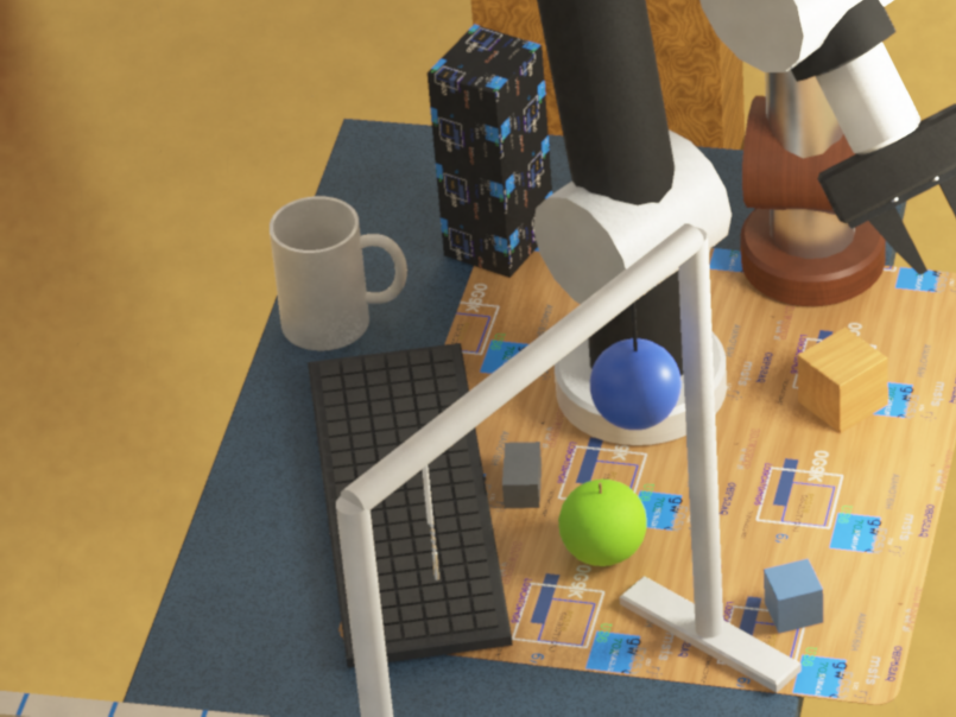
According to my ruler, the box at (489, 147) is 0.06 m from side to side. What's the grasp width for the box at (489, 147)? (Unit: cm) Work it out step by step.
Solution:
Real size ≈ 6.0 cm (your figure)
So the width is 6.0 cm.
